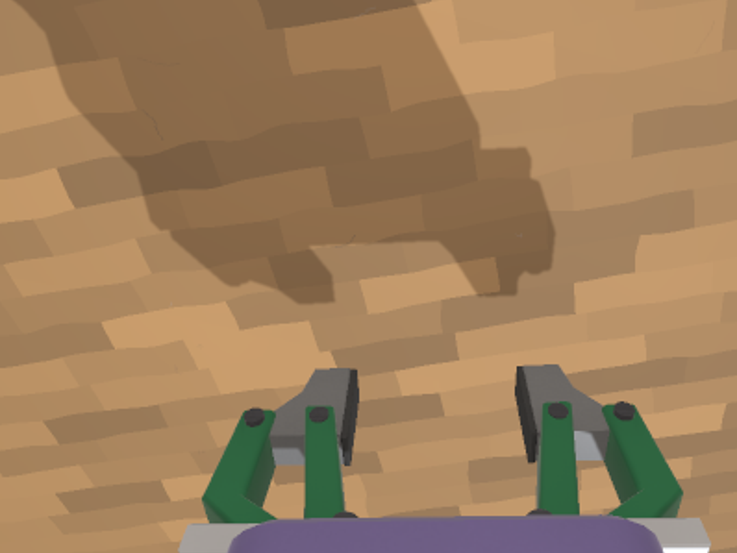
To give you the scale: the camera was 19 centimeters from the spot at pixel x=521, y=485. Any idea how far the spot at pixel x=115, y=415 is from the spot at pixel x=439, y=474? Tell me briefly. Straight line: 9.9 centimeters.
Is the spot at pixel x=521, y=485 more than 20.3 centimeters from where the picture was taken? No.
